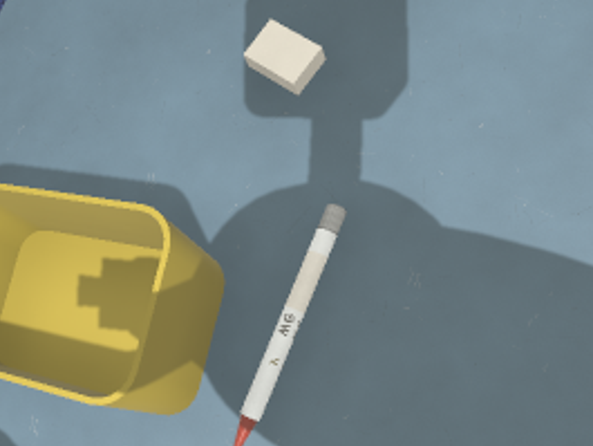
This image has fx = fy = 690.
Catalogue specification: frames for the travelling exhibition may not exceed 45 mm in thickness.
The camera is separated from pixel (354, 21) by 411 mm.
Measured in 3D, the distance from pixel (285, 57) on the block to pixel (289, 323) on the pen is 147 mm.
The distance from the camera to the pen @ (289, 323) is 354 mm.
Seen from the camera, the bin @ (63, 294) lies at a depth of 392 mm.
